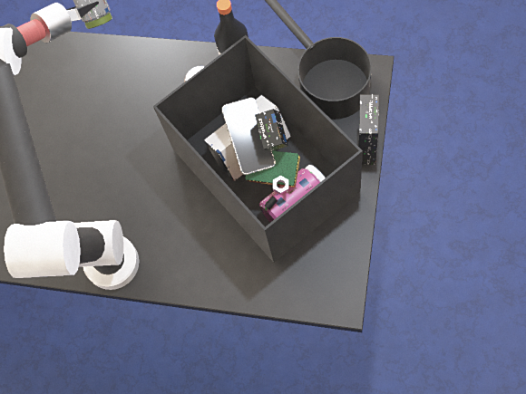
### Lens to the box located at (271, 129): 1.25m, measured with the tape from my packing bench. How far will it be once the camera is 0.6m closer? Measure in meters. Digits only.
0.65

